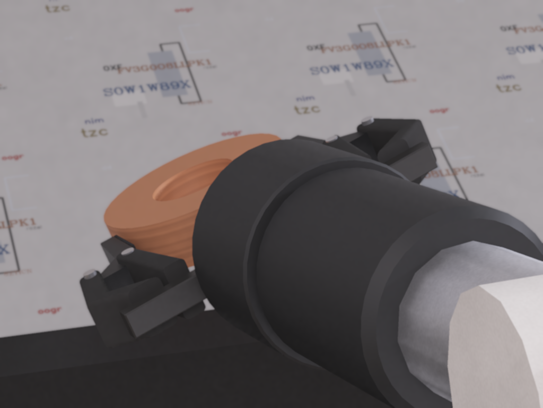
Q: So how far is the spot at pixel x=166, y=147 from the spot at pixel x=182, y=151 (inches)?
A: 0.8 inches
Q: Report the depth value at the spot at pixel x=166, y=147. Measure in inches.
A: 92 inches
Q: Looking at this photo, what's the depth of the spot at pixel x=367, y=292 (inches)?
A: 19.4 inches
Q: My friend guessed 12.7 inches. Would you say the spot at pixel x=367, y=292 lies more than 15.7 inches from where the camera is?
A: yes
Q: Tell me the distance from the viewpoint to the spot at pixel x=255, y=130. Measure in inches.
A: 93.5 inches
